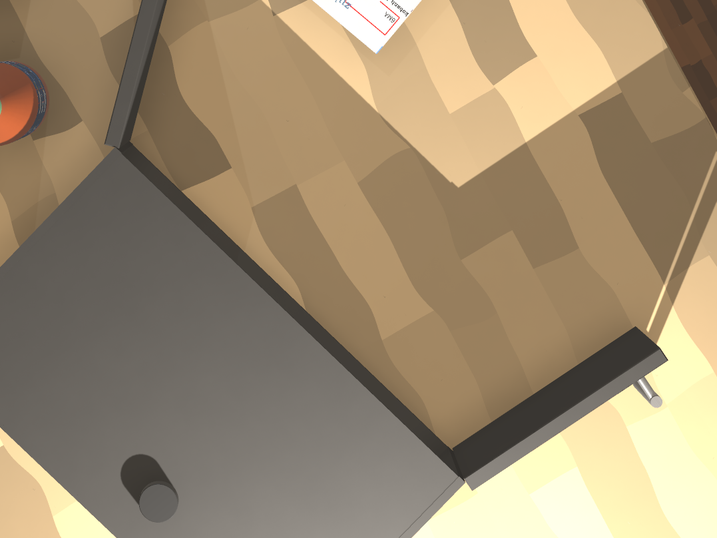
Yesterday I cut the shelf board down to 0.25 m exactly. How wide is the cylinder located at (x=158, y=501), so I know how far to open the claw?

0.03 m

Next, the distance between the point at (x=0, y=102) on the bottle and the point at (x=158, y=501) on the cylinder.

0.39 m

